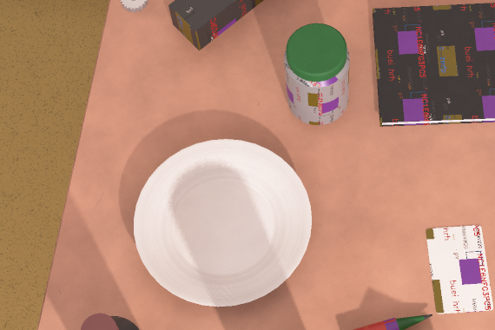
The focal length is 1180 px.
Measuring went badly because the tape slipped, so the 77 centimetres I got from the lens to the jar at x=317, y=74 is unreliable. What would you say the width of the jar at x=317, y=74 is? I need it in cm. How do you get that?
Depth ≈ 114.4 cm
Endpoints: (285, 74), (348, 74)
Size in the image = 348 − 285 = 63 px
Physical size = depth × size in the image / focal length = 114.4 × 63 / 1180 = 6.1 cm
